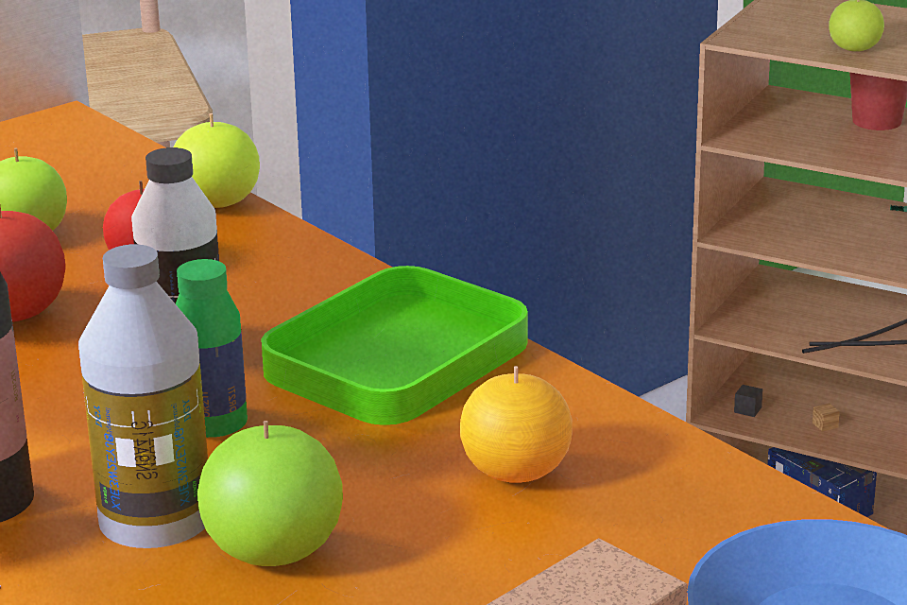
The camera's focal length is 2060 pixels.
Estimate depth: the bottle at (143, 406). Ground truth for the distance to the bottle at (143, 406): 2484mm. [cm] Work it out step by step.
Depth = 248.4 cm (from the question)
Answer: 248.4 cm
